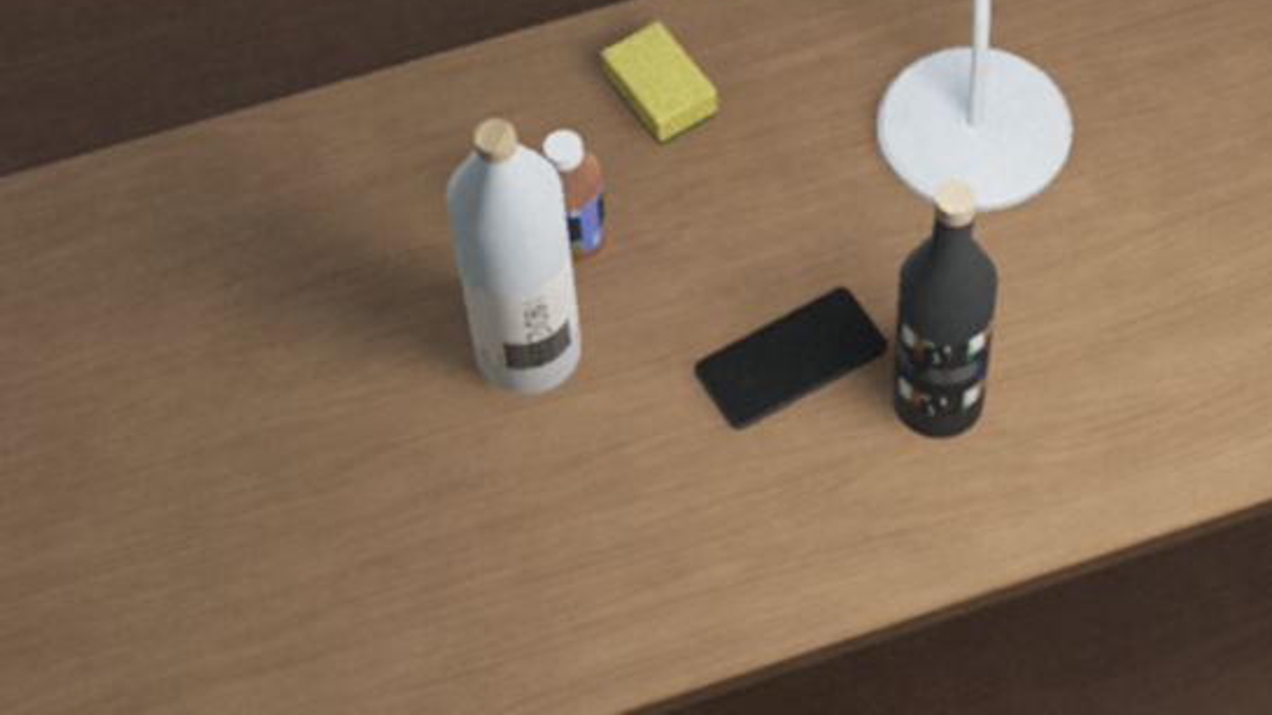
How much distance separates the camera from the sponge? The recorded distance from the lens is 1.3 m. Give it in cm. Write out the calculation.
Depth = 130.0 cm (your figure)
No estimate is needed, so the answer is 130.0 cm.
